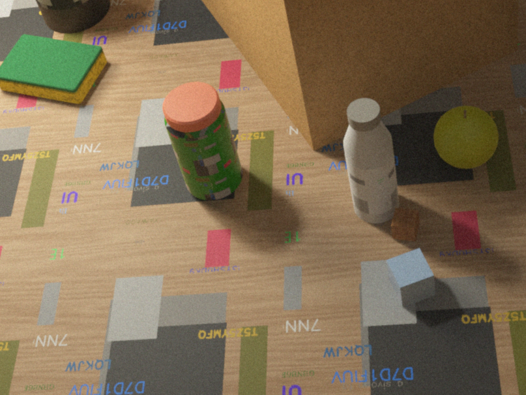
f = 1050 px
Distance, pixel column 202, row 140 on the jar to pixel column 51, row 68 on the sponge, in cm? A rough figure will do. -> ~30 centimeters
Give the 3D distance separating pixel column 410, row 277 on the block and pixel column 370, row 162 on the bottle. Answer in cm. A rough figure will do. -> ~11 centimeters
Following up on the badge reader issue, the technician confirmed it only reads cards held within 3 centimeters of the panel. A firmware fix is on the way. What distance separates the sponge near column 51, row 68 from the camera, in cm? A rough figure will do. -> ~125 centimeters
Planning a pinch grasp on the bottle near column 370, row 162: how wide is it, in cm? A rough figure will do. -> ~4 centimeters
